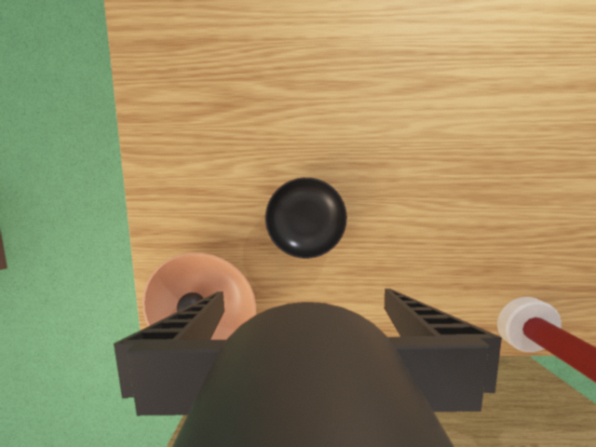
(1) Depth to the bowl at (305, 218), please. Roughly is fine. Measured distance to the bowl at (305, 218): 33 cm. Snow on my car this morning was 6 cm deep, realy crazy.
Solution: 33 cm
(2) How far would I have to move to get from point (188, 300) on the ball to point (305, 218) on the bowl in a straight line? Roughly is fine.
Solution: 19 cm
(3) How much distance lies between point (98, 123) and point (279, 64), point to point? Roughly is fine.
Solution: 94 cm
